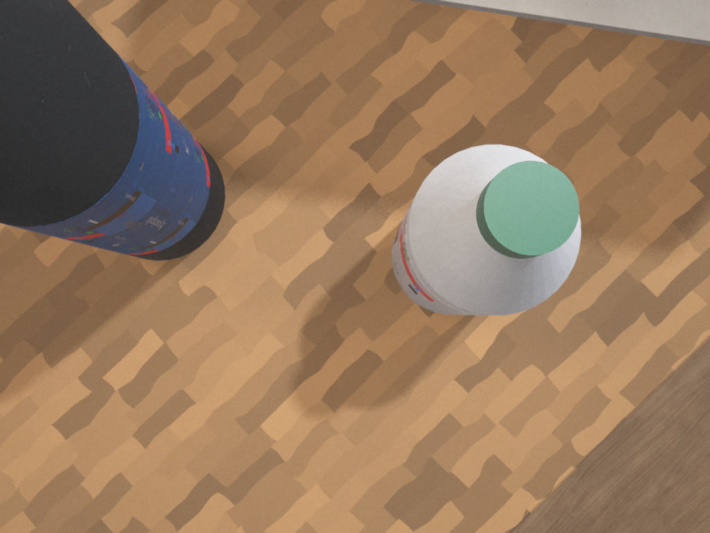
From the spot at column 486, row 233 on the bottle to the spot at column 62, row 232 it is 15.6 centimeters.
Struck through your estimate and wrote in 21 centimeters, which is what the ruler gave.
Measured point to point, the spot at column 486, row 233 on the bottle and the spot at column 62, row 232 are 21 centimeters apart.
